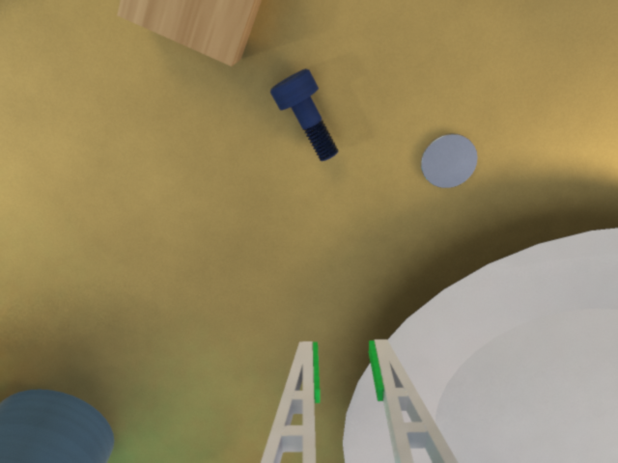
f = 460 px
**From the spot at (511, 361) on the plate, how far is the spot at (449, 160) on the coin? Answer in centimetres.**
10.3 cm.

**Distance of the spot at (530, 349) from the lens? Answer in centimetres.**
21 cm.

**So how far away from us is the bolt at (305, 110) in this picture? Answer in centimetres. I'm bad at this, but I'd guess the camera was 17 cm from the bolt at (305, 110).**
15.6 cm.

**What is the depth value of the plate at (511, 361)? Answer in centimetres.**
21.3 cm.

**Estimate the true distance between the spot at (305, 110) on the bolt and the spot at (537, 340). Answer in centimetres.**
14.6 cm.

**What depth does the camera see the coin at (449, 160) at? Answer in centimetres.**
17.4 cm.

